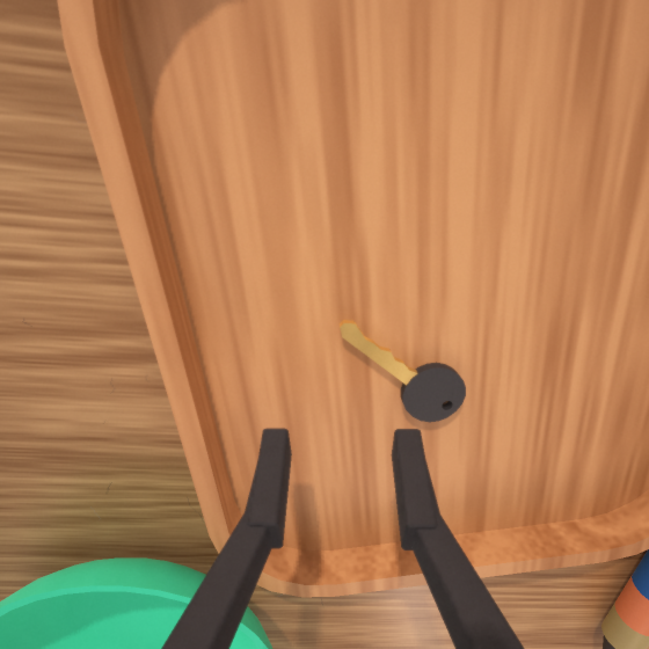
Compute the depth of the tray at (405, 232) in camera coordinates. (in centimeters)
13

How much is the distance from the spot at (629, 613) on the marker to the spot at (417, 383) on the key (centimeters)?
17

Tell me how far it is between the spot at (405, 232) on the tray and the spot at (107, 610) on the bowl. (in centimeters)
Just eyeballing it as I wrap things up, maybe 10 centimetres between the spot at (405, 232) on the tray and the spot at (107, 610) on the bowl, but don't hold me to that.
21

